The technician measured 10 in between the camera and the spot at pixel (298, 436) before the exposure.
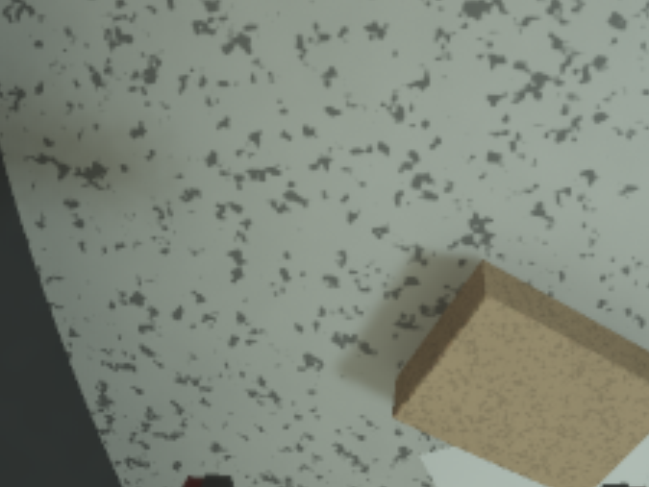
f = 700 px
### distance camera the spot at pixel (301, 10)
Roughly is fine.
roughly 7 in

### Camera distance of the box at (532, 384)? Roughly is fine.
roughly 8 in

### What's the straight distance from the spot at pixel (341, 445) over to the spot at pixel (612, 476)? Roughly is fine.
roughly 4 in

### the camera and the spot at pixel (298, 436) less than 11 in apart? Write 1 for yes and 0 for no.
1

